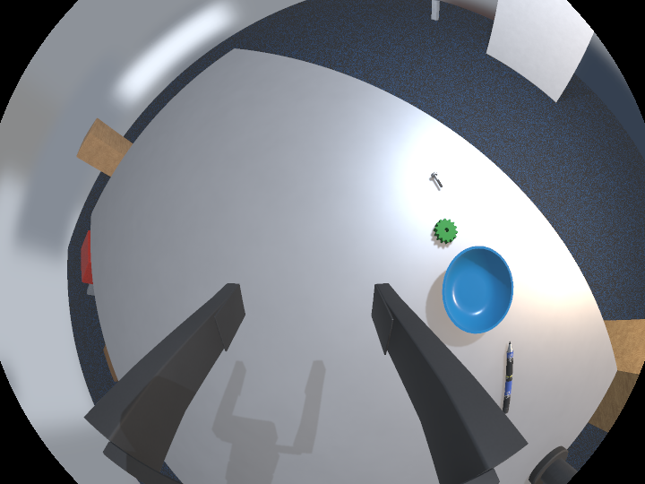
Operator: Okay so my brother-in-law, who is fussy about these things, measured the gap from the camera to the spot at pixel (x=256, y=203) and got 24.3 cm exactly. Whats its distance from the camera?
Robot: 24.3 cm
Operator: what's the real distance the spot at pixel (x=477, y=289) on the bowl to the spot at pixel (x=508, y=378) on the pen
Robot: 10.7 cm
